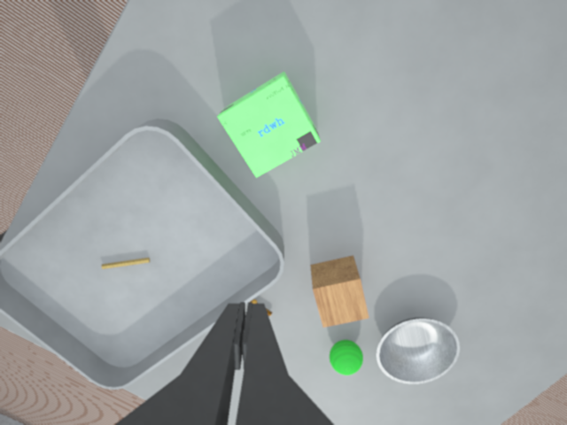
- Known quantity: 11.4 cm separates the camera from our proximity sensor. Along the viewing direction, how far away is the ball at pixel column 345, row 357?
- 48.2 cm
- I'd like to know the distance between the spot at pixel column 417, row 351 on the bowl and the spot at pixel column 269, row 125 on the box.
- 33.3 cm
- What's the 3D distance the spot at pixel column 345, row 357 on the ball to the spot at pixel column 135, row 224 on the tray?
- 27.5 cm
